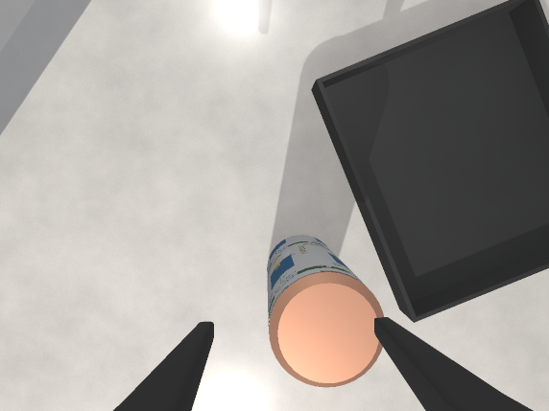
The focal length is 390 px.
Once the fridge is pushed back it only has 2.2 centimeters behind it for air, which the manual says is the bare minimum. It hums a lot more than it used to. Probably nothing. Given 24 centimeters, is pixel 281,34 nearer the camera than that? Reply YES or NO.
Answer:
NO.
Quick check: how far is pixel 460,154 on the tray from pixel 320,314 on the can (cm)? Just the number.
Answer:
20
